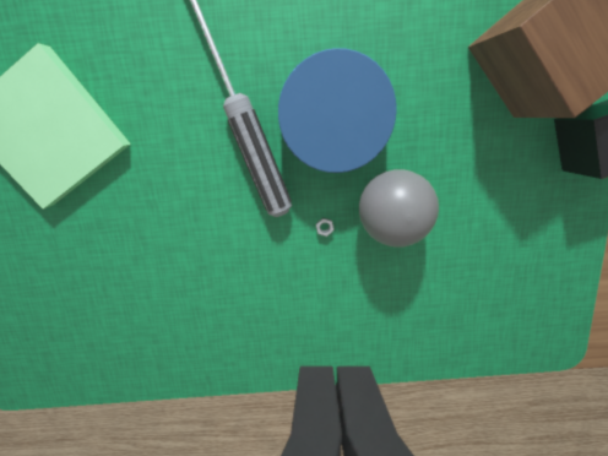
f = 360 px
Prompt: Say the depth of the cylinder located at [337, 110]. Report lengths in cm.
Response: About 18.2cm.

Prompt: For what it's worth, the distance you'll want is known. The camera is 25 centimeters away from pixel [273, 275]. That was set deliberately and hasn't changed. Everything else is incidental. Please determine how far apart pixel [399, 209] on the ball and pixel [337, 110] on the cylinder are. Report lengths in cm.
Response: About 6.1cm.

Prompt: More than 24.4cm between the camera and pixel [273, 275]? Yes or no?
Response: Yes.

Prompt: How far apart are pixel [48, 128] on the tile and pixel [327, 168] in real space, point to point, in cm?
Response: About 16.2cm.

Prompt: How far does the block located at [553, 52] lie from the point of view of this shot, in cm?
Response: About 16.5cm.

